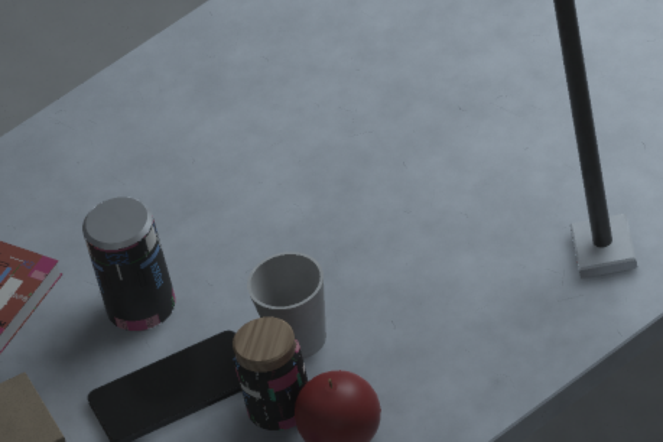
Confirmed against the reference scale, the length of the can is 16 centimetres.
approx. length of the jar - 13 centimetres
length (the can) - 16 centimetres
